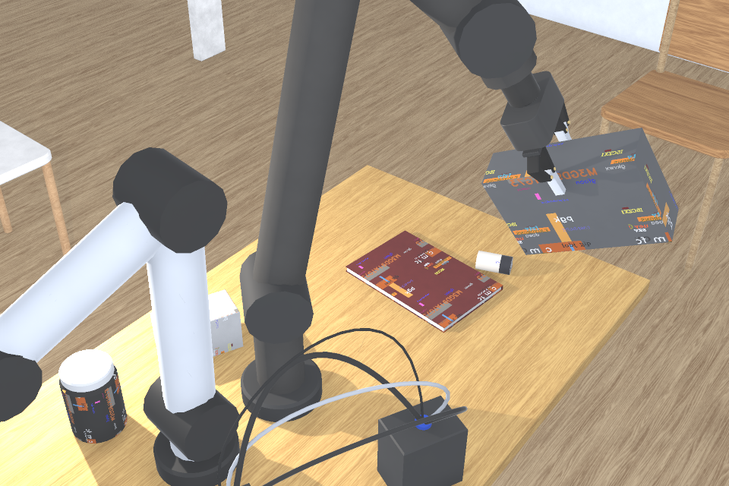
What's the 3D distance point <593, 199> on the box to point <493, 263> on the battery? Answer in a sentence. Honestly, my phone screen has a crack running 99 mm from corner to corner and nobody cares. The segment joining point <593, 199> on the box and point <493, 263> on the battery has a length of 407 mm.
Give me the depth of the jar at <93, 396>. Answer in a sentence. The z-distance from the camera to the jar at <93, 396> is 1186 mm.
